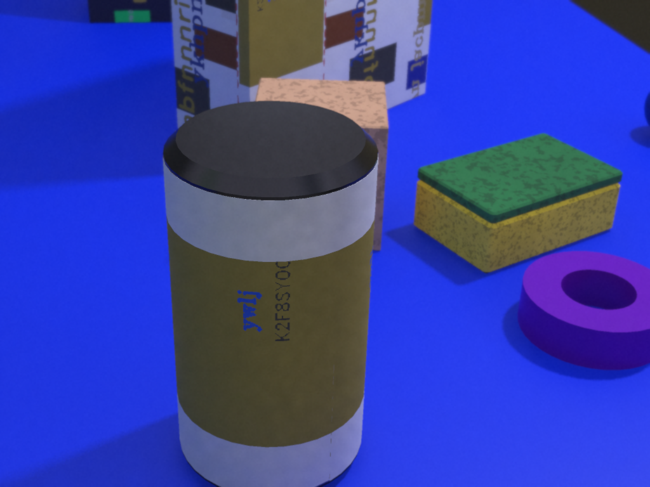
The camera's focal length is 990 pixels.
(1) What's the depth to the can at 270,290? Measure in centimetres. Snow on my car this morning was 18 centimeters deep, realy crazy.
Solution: 29 centimeters
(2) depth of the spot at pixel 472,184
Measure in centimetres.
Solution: 48 centimeters
